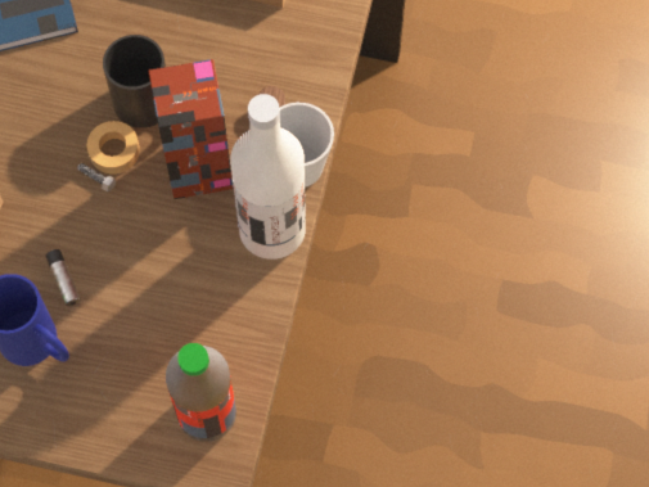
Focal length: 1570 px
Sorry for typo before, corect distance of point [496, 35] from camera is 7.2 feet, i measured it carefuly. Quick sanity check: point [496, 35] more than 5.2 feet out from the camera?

Yes

